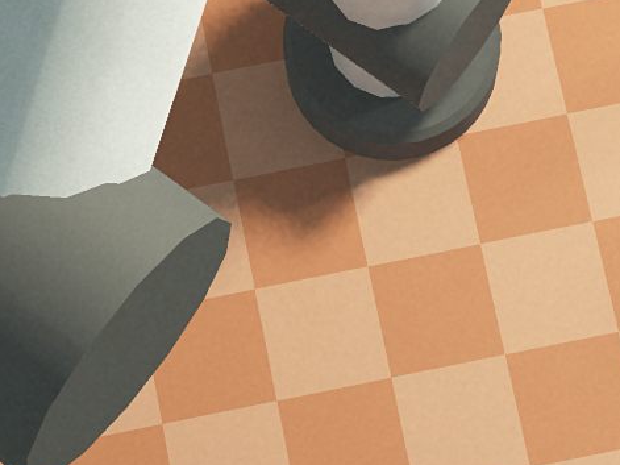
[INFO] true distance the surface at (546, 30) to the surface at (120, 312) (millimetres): 581
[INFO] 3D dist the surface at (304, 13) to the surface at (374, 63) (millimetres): 38
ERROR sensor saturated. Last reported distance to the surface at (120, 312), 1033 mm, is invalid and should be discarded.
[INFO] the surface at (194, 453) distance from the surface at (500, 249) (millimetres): 175
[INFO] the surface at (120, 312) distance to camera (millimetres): 459
